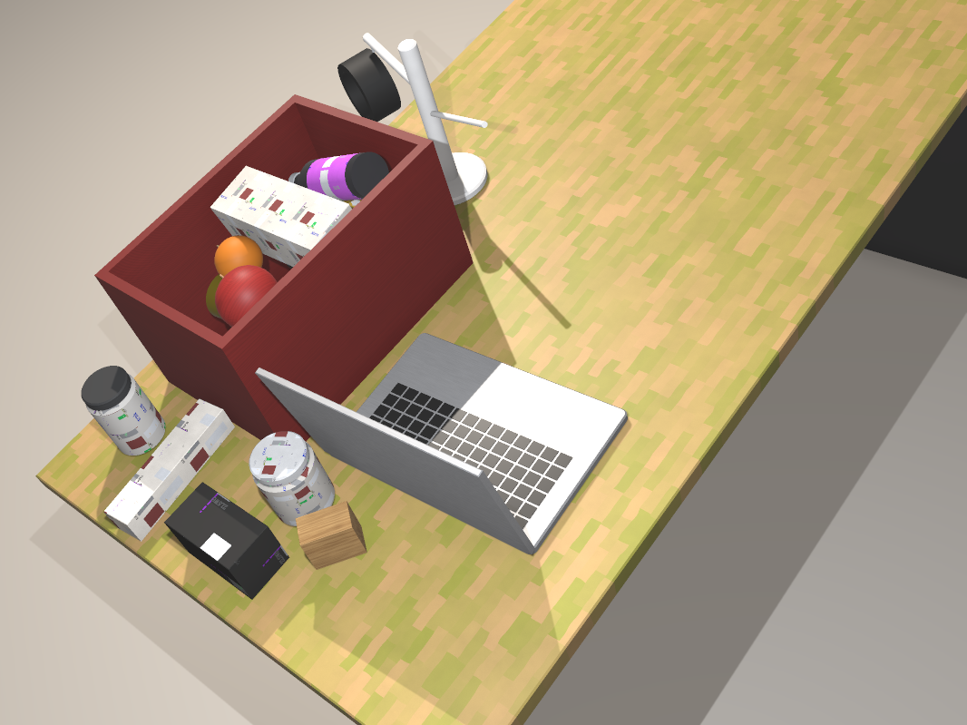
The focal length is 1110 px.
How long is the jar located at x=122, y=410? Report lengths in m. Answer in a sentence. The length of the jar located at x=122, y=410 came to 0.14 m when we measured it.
It's 0.14 m long.
